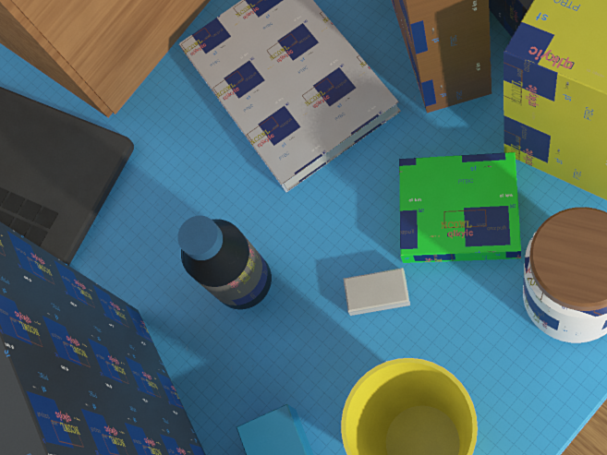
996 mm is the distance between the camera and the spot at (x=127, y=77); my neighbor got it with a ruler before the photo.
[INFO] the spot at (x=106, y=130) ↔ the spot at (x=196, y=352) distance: 271 mm.
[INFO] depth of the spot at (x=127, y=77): 996 mm.
